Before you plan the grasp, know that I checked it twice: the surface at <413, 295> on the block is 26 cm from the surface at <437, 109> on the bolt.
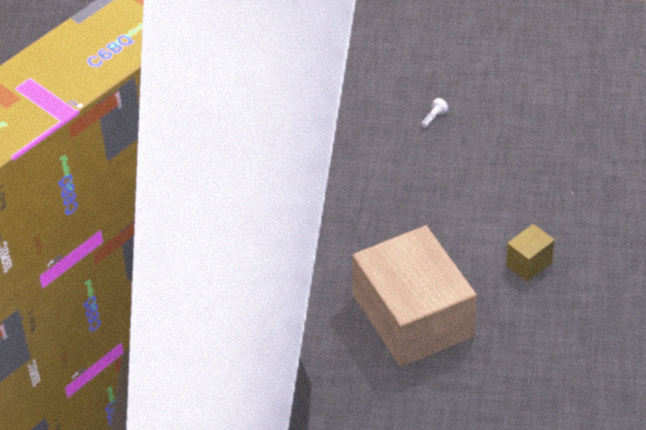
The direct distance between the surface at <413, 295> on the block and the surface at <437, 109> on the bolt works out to 26 cm.
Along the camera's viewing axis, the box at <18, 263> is 118.9 cm out.
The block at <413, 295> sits 145.5 cm from the camera.
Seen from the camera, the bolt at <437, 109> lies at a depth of 165.8 cm.
